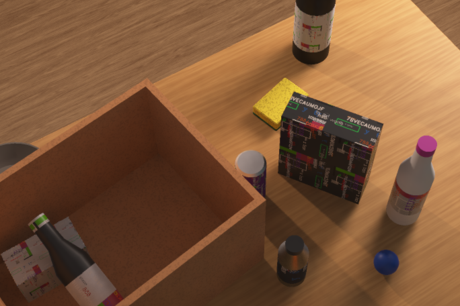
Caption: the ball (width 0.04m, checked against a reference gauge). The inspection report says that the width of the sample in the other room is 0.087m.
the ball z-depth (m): 1.28
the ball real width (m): 0.04
